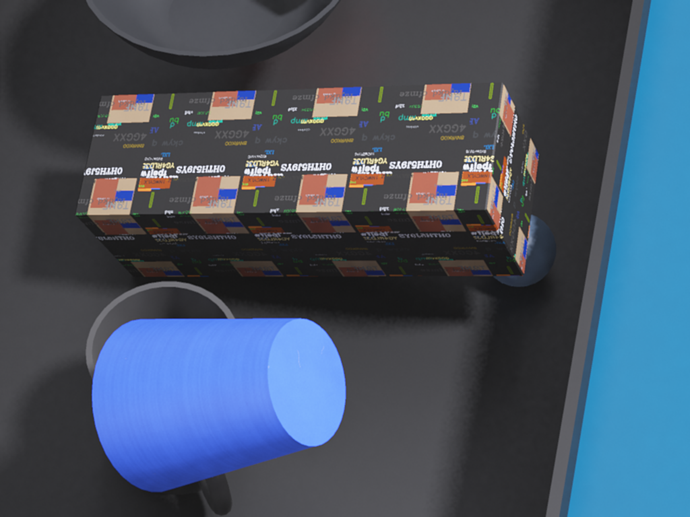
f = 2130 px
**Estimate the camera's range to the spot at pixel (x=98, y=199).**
110.2 centimetres

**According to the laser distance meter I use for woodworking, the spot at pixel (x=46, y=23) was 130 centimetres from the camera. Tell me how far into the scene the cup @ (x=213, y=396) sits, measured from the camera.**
95.3 centimetres

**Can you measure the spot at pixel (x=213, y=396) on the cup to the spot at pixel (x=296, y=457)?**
18.4 centimetres

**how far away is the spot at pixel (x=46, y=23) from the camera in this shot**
130 centimetres

